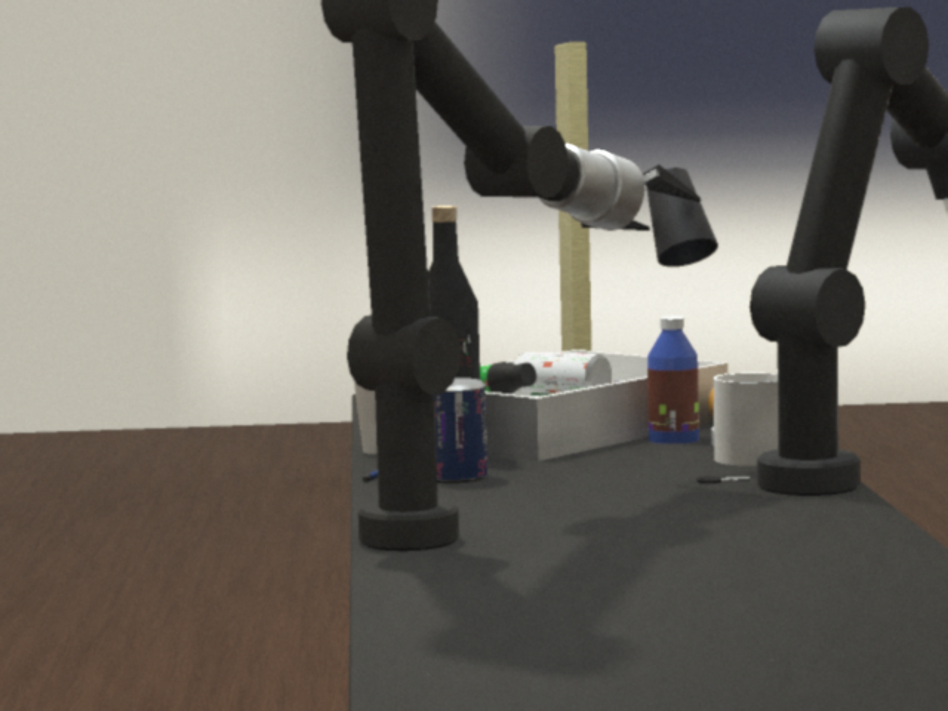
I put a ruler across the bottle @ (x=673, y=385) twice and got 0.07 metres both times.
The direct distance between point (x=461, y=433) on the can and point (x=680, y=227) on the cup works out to 0.4 metres.
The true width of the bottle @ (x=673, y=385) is 0.07 metres.
